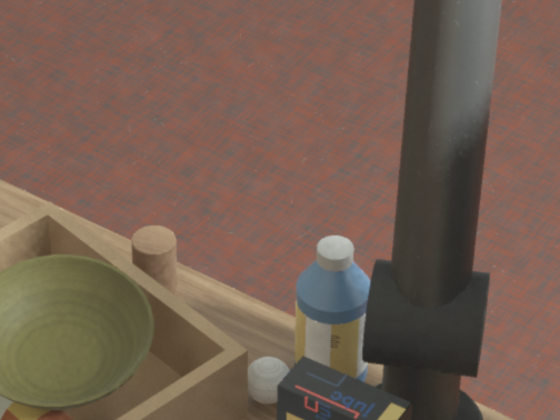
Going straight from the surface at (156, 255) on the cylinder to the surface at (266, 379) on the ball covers 0.16 m.
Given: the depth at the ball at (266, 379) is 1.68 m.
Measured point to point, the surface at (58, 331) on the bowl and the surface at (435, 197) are 0.37 m apart.
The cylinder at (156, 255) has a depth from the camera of 1.76 m.
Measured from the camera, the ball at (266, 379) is 1.68 m away.
